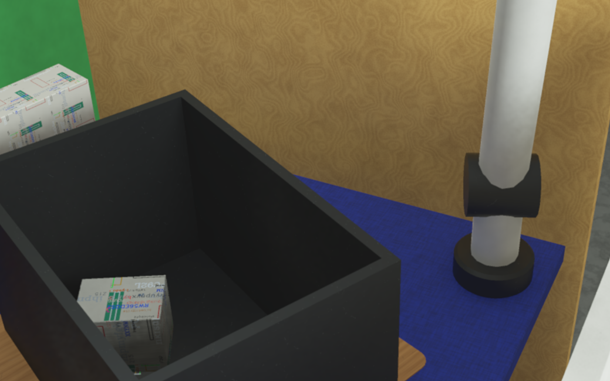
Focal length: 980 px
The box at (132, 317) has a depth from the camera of 1010 mm.
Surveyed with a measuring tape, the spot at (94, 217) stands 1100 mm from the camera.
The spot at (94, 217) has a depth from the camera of 1100 mm.
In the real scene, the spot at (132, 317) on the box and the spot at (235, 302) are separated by 159 mm, point to point.
